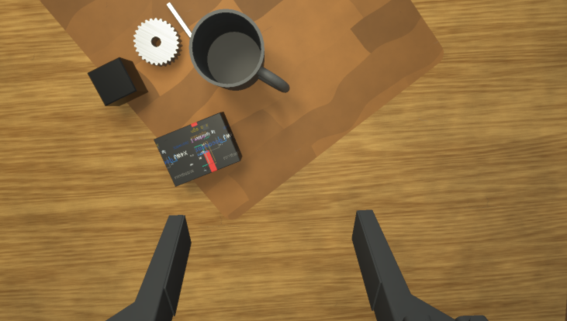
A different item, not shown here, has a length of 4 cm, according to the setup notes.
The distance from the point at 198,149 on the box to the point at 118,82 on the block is 11 cm.
